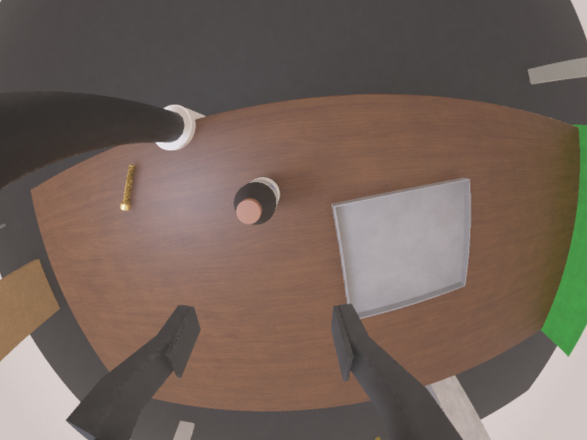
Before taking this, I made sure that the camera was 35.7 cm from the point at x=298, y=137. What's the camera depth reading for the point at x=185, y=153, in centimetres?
Roughly 36.1 centimeters
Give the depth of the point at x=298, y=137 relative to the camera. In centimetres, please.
35.7 centimeters
